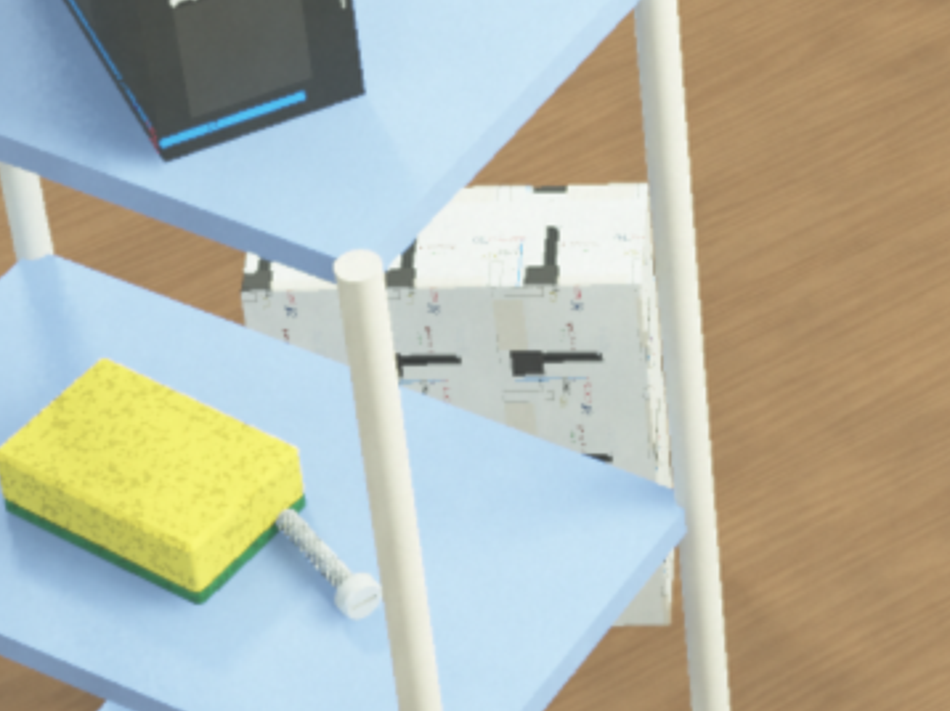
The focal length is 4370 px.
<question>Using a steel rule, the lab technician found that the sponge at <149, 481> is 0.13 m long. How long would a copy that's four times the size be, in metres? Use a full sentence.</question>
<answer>That would be 0.52 m.</answer>
